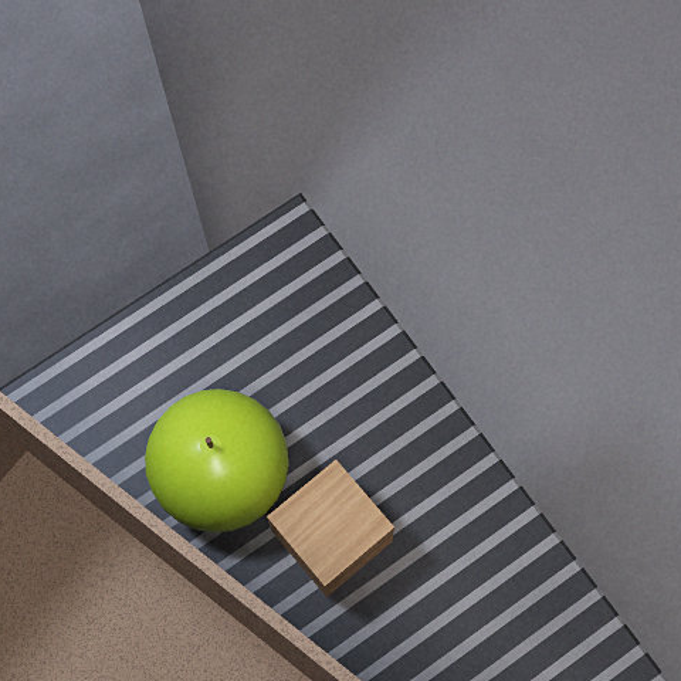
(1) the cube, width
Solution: 4.1 centimetres
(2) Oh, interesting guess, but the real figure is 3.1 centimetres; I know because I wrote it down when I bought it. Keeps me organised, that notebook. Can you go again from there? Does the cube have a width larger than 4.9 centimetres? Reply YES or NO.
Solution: NO
